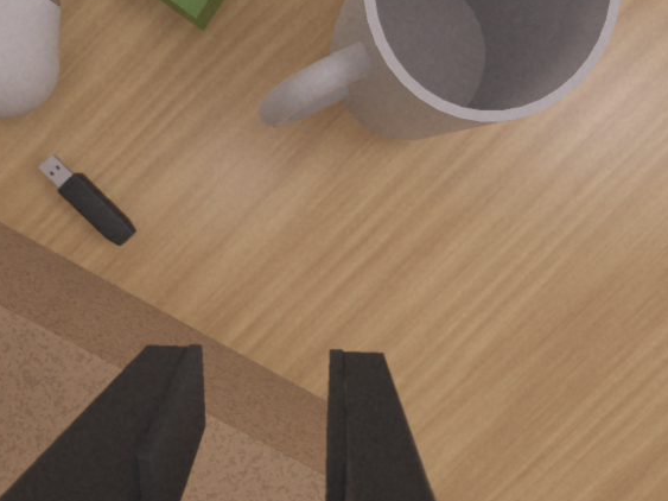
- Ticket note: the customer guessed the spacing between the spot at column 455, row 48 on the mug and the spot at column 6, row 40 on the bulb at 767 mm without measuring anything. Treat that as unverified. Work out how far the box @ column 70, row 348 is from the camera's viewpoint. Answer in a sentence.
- The camera is 185 mm from the box @ column 70, row 348.
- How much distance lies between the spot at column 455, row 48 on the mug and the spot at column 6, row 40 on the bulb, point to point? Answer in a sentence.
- The distance is about 178 mm.
